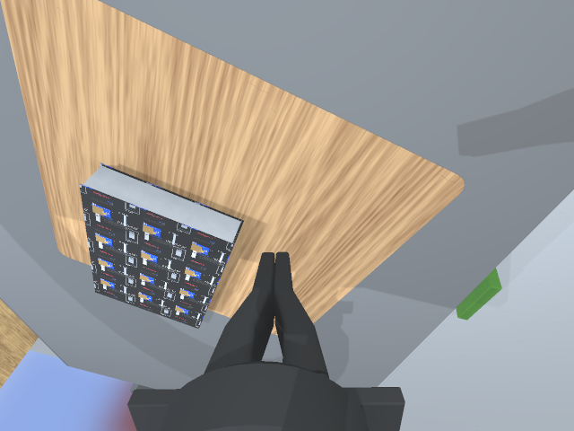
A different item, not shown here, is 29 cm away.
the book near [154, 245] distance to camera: 35 cm
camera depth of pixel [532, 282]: 166 cm
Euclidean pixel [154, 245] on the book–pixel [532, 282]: 192 cm
